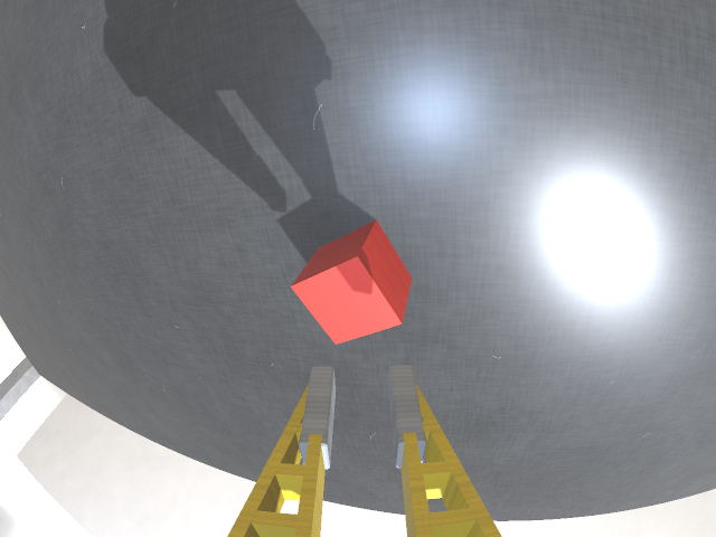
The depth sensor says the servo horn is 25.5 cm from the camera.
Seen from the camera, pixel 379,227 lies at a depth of 16.7 cm.
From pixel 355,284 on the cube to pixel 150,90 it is 16.4 cm.
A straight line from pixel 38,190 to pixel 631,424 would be 58.5 cm long.
